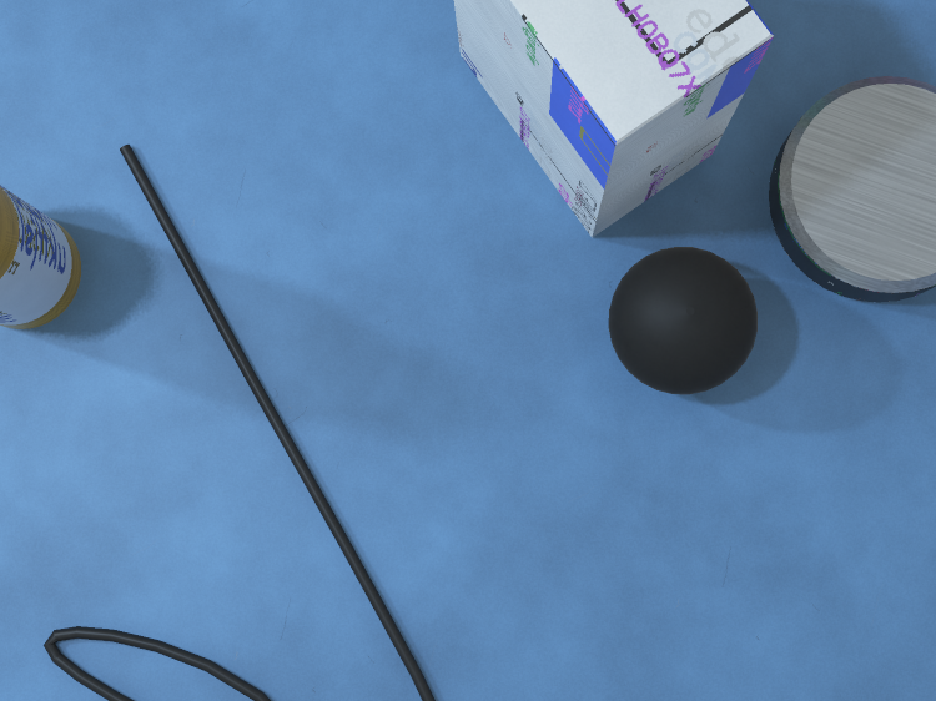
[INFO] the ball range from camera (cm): 60.2
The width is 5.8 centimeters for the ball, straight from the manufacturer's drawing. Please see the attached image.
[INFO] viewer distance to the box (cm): 53.6
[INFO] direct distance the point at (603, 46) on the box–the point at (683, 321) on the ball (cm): 14.2
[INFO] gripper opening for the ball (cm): 5.8
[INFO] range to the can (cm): 66.4
